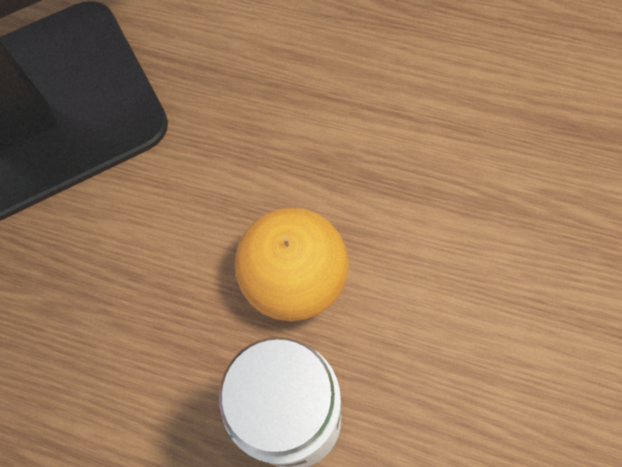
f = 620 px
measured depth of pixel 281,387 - 30.5 cm
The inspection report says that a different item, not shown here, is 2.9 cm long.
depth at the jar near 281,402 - 30.2 cm
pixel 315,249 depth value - 39.3 cm
